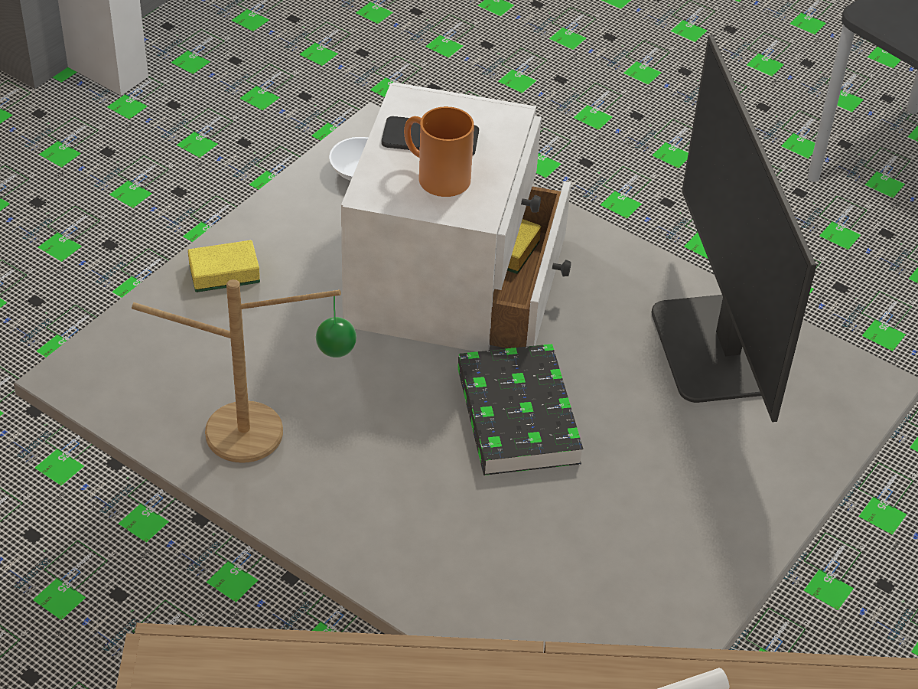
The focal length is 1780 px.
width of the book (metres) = 0.15
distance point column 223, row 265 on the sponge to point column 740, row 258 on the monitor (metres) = 0.83
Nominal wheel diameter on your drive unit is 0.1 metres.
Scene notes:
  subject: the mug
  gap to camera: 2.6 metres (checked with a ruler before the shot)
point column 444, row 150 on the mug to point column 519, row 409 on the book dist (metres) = 0.4
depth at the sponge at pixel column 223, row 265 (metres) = 2.86
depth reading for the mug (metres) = 2.6
